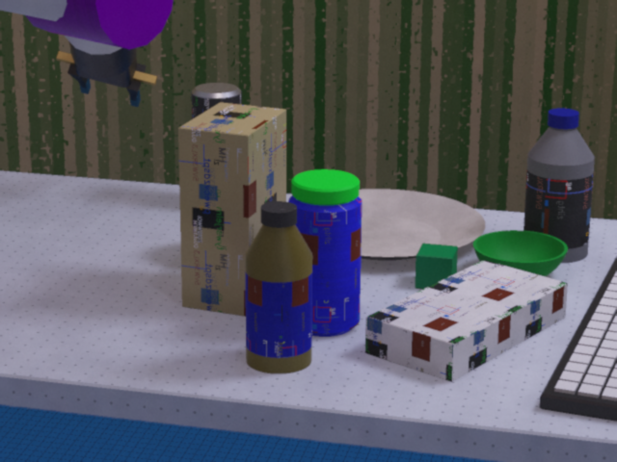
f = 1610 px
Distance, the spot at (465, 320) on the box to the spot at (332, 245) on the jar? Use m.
0.13 m
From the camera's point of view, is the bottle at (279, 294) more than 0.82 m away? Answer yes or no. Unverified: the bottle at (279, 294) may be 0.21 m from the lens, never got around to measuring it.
Yes
